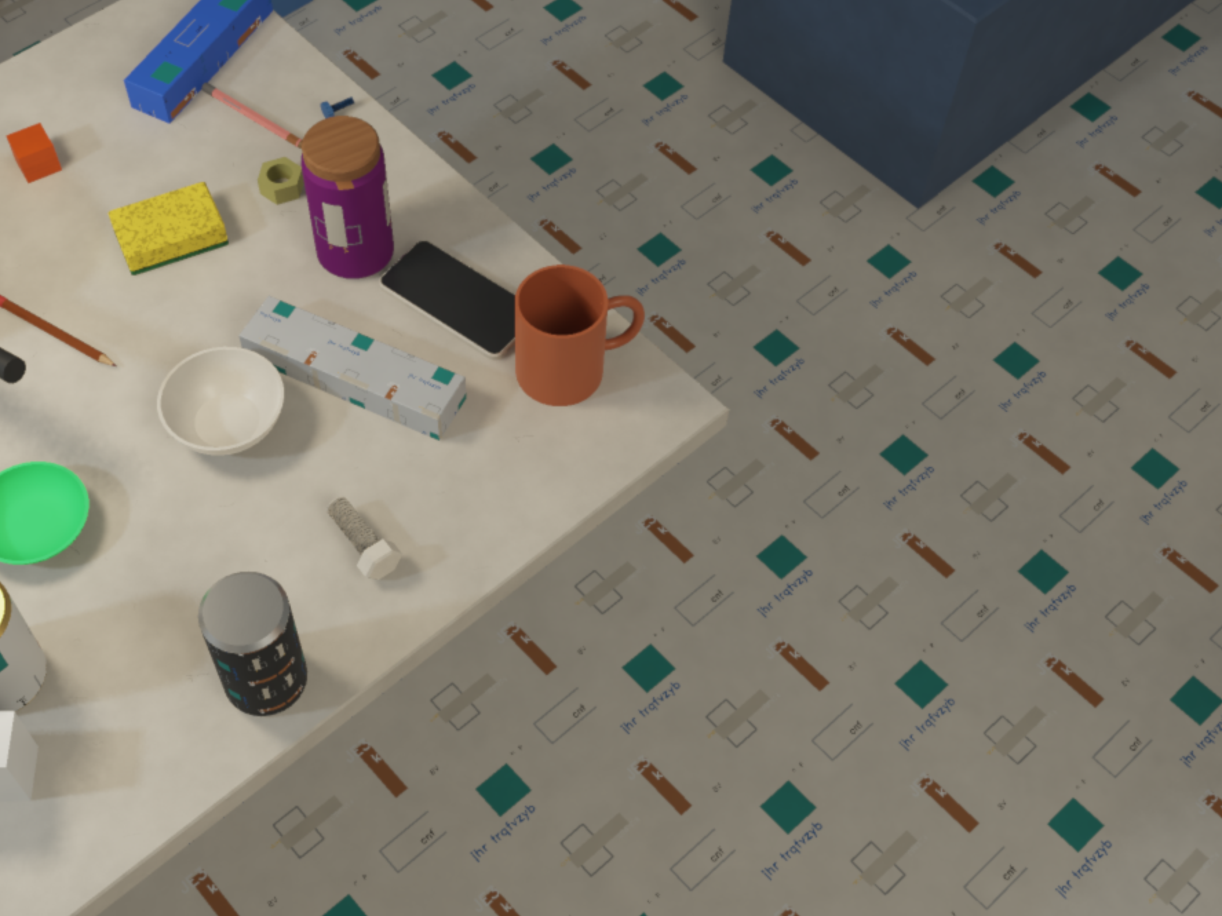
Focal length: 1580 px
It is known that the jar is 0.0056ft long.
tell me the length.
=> 0.0056ft can't be right. It looks like about 0.5ft.
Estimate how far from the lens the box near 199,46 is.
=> Approx. 5.2ft
